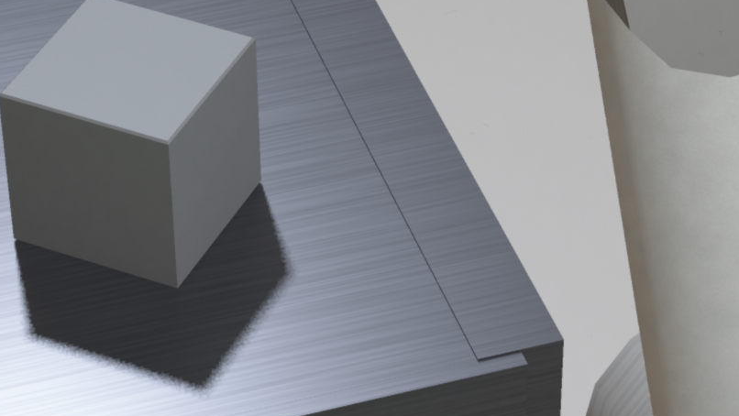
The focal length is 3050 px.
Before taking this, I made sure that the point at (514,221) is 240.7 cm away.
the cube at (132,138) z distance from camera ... 55.1 cm.
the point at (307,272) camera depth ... 57.4 cm.
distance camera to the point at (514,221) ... 240.7 cm.
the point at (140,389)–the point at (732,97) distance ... 32.2 cm.
